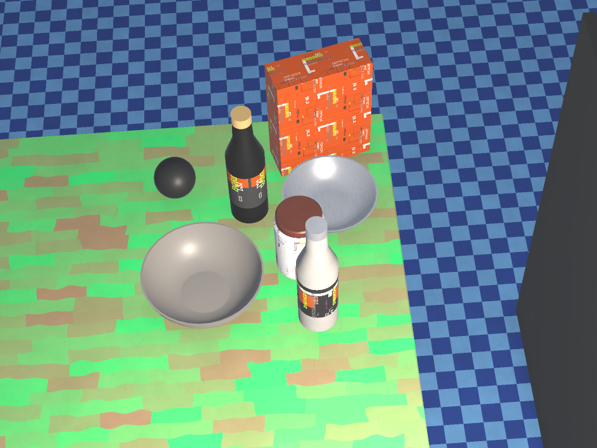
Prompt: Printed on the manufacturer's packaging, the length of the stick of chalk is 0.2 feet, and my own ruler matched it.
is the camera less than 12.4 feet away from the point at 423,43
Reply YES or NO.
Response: YES

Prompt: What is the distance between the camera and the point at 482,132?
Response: 9.7 feet

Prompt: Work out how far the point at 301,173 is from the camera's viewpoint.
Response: 6.5 feet

